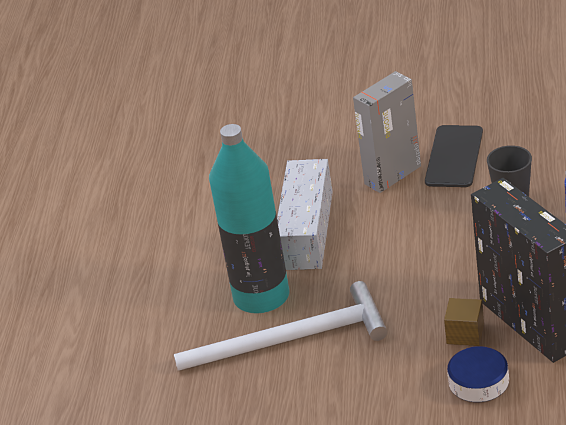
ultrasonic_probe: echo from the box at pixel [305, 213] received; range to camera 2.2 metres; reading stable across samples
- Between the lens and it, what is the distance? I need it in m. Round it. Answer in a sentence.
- The answer is 2.2 metres.
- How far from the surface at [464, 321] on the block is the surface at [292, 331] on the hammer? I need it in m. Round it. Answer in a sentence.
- It comes to 0.2 metres.
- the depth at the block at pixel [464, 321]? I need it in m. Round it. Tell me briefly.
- 2 metres from the camera.
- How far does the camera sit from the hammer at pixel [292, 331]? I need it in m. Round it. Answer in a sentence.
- The depth is 2.1 metres.
